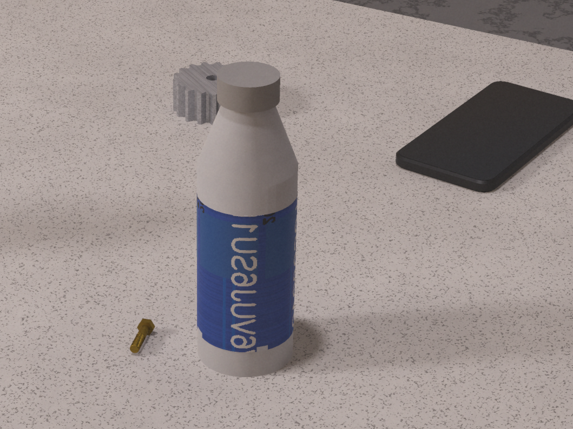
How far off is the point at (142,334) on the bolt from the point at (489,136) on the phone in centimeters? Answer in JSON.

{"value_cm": 31.4}

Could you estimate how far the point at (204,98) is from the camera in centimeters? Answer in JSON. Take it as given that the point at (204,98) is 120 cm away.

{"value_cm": 120}

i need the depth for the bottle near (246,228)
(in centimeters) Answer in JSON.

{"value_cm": 88.2}

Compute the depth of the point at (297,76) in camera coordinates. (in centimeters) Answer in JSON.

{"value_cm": 128.4}

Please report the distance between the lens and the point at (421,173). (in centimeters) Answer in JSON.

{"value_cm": 114.5}

